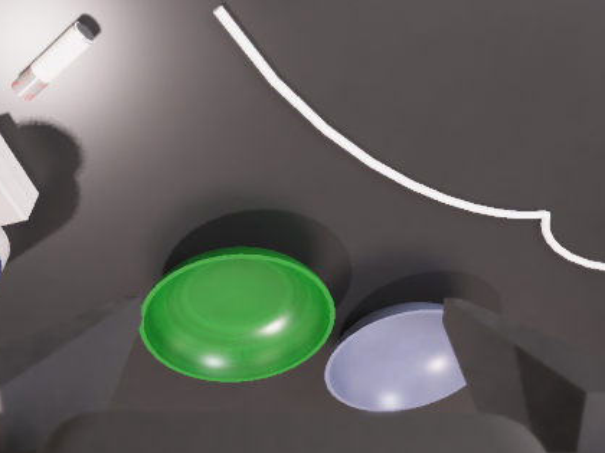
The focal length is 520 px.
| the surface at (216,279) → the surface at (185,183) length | 2.9 inches |
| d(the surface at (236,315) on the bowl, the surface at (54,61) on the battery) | 7.8 inches |
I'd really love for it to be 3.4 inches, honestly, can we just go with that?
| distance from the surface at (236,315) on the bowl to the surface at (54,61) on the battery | 7.8 inches |
